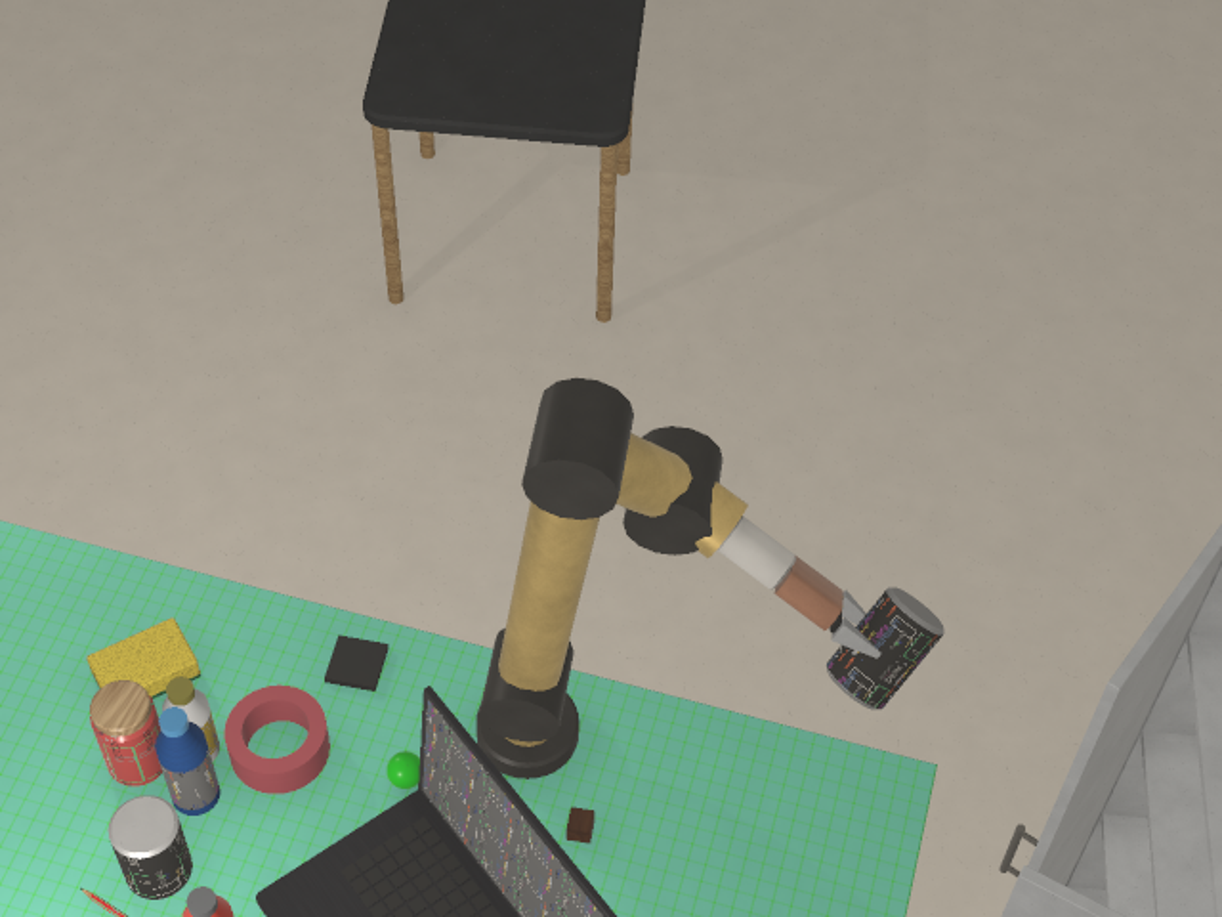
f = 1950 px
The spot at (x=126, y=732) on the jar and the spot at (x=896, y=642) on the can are 2.8 ft apart.
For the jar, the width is 0.2 ft.
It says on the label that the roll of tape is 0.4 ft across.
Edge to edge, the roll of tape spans 0.4 ft.
